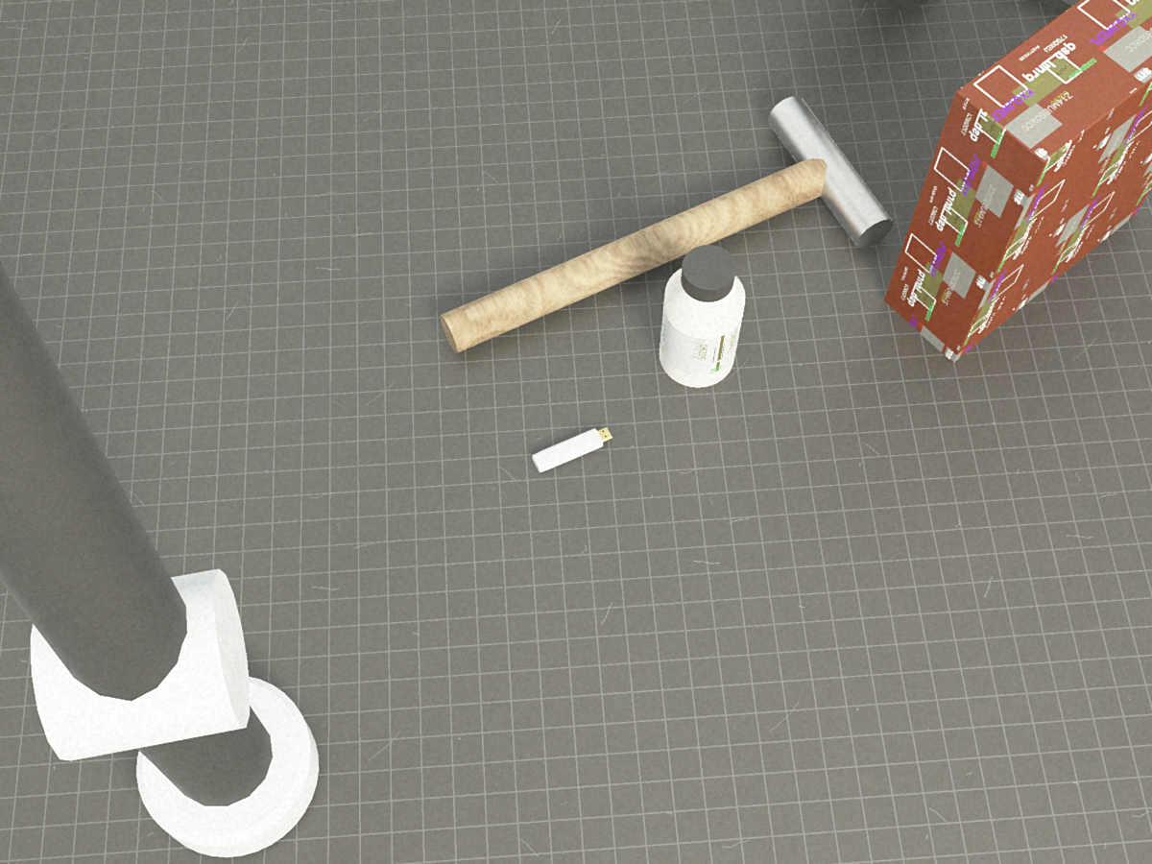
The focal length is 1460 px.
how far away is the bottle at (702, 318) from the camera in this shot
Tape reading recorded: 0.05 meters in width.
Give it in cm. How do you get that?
True size = 5.0 cm, as given
Edge pixels: (664, 311), (741, 320)
Size in the image = √((741 - 664)² + (320 - 311)²) = 78 px
Distance = focal length × true size / size in the image = 1460 × 5.0 / 78 = 93.6 cm
